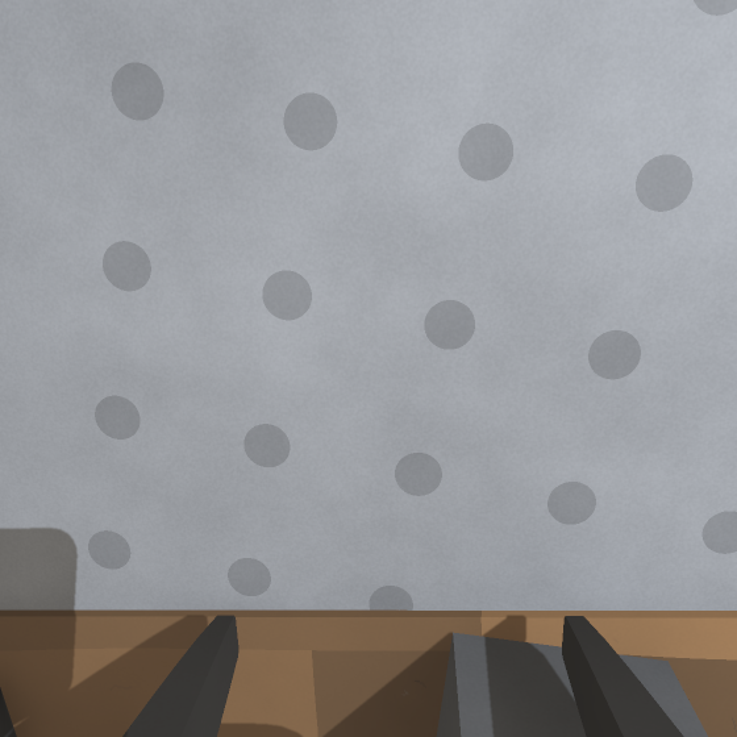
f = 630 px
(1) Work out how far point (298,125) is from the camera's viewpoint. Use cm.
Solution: about 13.5 cm
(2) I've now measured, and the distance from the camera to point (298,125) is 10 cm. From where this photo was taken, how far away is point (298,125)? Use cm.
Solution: 10 cm
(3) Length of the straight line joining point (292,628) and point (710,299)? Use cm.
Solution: about 9.6 cm
